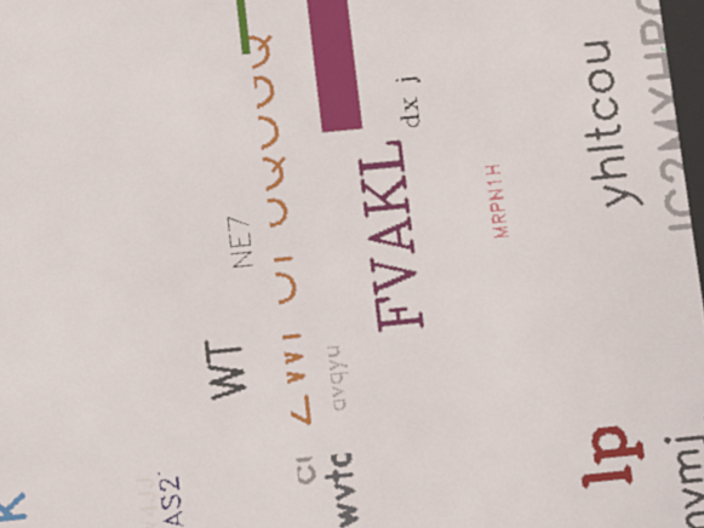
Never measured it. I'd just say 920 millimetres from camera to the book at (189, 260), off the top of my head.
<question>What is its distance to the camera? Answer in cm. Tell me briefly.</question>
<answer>In camera coordinates, the book at (189, 260) has a depth of 59.5 cm.</answer>
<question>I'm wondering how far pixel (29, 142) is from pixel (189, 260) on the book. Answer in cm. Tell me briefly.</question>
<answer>From pixel (189, 260) on the book to pixel (29, 142) it is 4.3 cm.</answer>
